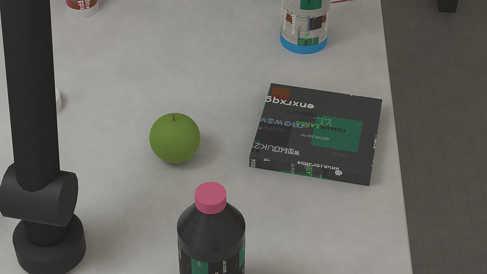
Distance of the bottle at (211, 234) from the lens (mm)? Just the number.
838

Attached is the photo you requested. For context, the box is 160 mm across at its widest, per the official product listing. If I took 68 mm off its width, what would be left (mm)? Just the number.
92

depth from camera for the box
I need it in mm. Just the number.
1191

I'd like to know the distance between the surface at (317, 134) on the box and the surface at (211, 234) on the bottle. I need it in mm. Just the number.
322

